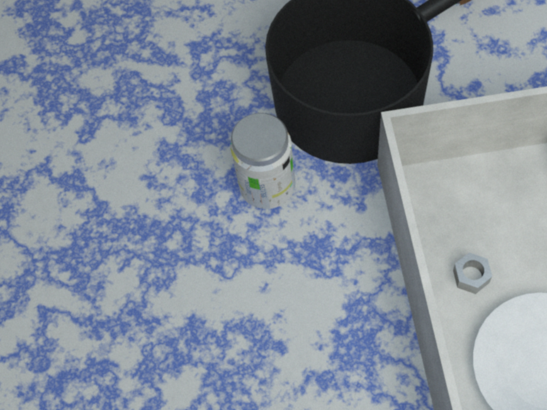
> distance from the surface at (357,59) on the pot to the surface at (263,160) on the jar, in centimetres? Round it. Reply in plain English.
Taking depth into account, the surface at (357,59) on the pot and the surface at (263,160) on the jar are 27 centimetres apart.
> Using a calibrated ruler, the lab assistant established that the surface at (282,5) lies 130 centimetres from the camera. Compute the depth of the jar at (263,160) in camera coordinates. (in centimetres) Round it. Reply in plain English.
The camera sees the jar at (263,160) at a depth of 103 centimetres.
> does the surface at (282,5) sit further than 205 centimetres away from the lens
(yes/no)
No
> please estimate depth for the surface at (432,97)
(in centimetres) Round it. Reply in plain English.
The z-distance from the camera to the surface at (432,97) is 120 centimetres.
